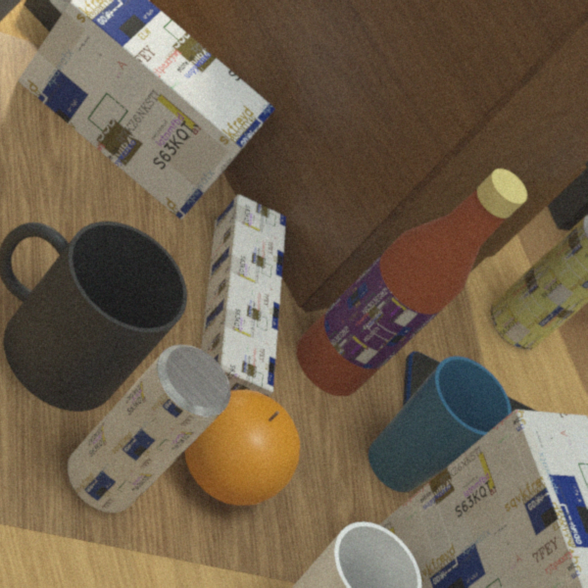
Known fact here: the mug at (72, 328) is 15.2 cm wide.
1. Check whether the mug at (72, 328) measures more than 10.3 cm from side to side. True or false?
True.
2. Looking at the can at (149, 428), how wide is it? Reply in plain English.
The physical width of the can at (149, 428) comes out to 6.4 cm.
